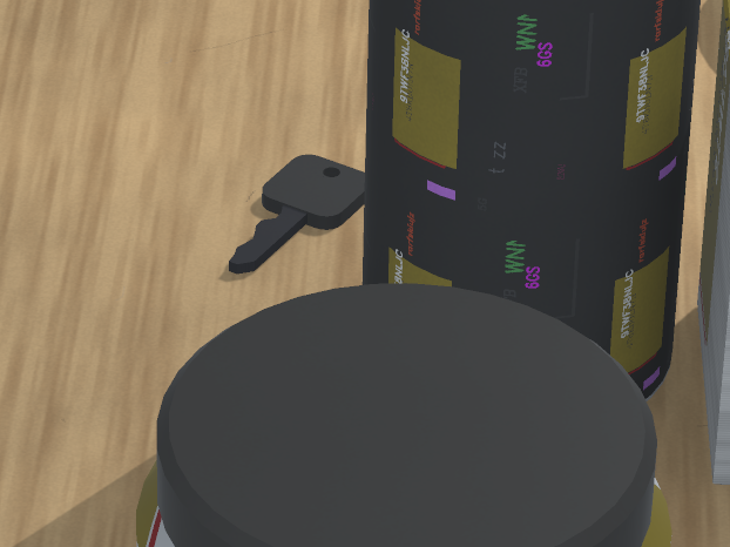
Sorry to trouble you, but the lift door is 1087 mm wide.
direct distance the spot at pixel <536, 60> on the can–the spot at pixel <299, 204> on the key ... 133 mm.
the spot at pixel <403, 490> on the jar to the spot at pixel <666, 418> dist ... 224 mm.
